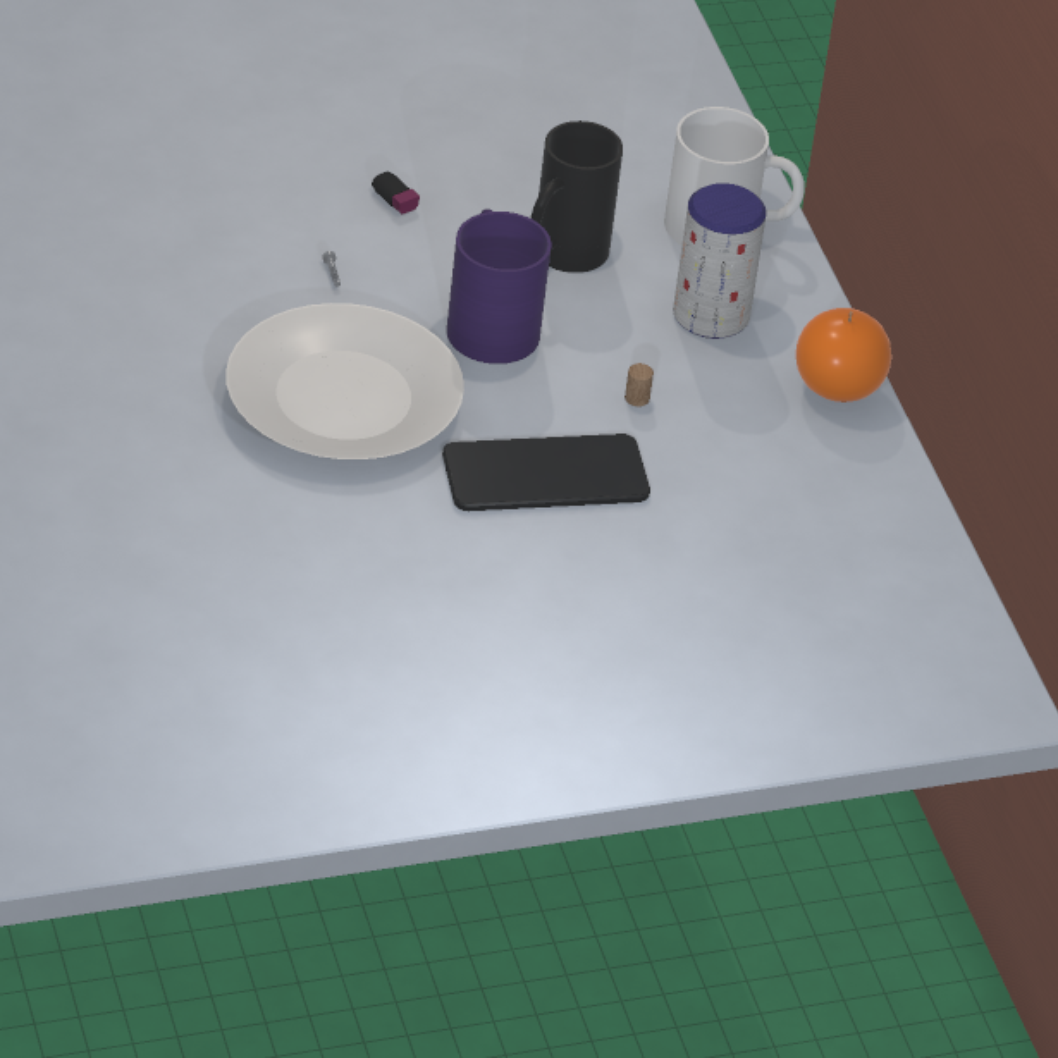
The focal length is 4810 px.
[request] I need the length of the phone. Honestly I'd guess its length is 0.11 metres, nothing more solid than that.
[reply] Approx. 0.16 metres.
